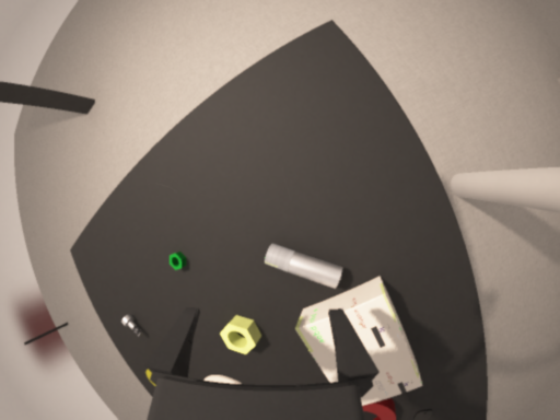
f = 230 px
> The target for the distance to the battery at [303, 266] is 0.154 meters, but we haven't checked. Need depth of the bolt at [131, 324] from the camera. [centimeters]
approx. 30.4 centimeters
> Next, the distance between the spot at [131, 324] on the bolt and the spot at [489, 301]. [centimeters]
approx. 126.4 centimeters
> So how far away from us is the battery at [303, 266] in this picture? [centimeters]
approx. 20.2 centimeters
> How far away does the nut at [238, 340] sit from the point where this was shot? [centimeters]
approx. 24.7 centimeters
